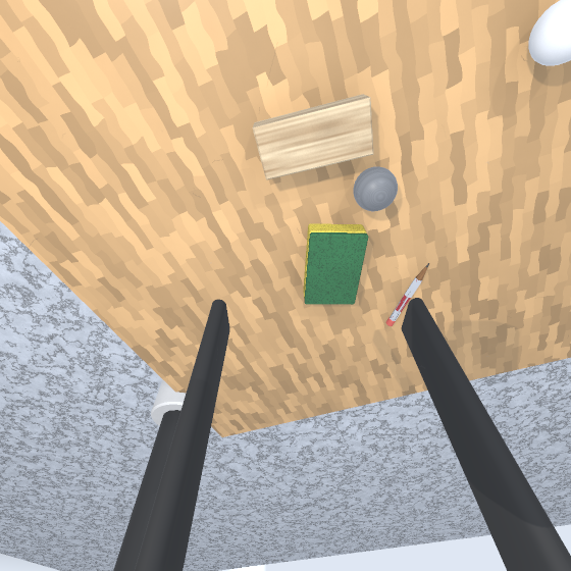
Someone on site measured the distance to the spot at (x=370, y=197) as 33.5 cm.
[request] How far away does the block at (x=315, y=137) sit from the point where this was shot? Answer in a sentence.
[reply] The camera sees the block at (x=315, y=137) at a depth of 30.9 cm.
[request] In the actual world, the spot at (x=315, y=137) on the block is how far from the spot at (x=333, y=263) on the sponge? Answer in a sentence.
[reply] The vector from the spot at (x=315, y=137) on the block to the spot at (x=333, y=263) on the sponge has a length of 15.5 cm.
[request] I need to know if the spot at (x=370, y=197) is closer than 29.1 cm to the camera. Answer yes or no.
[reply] no
